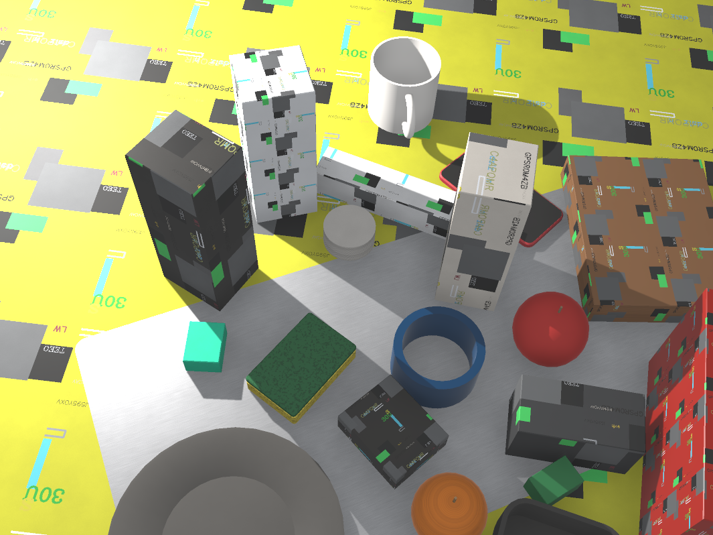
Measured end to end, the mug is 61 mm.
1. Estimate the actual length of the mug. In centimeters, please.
6.1
